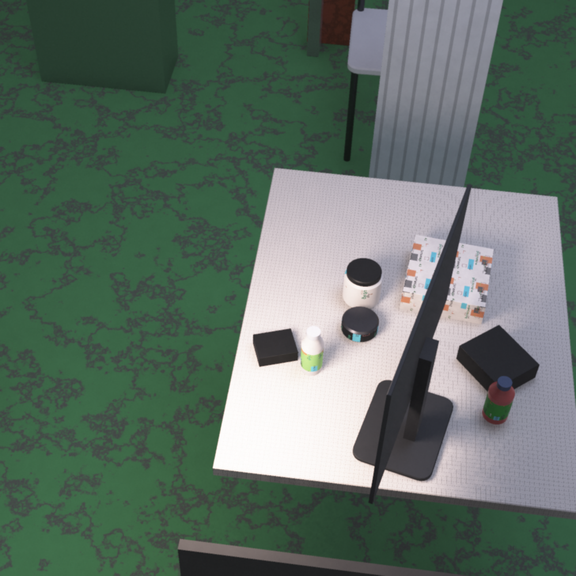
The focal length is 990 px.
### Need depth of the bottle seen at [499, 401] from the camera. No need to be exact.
approximately 2.1 m

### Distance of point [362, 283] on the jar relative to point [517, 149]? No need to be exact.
approximately 2.1 m

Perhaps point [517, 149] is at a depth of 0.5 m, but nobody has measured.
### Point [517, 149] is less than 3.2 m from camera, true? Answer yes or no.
no

